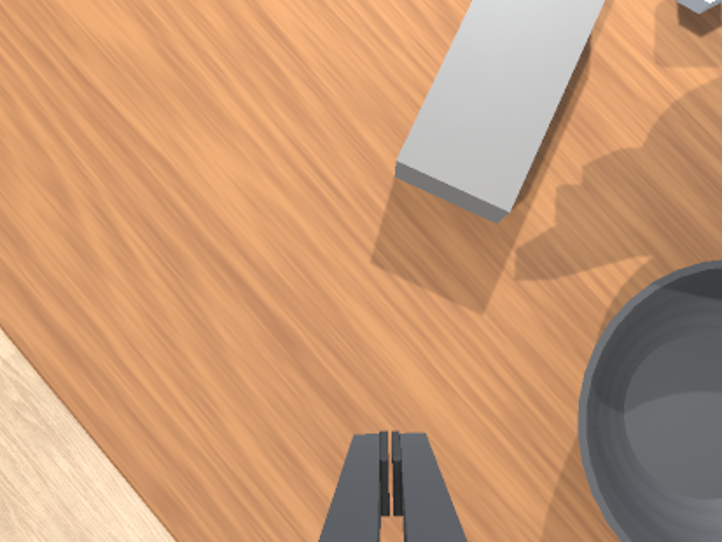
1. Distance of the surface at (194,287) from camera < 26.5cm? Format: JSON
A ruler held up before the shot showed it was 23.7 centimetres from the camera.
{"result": true}
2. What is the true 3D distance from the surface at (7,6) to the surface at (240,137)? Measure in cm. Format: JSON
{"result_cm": 10.4}
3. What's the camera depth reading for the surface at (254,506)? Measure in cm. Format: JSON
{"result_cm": 23}
